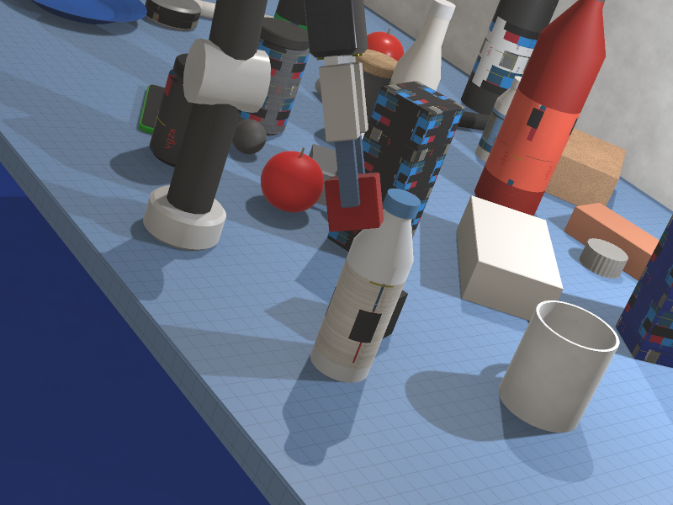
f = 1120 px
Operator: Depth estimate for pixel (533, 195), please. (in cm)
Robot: Approx. 148.2 cm
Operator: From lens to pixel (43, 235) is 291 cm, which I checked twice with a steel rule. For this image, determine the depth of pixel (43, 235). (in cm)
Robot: 291 cm
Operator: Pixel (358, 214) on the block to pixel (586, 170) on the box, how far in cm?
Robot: Approx. 86.4 cm
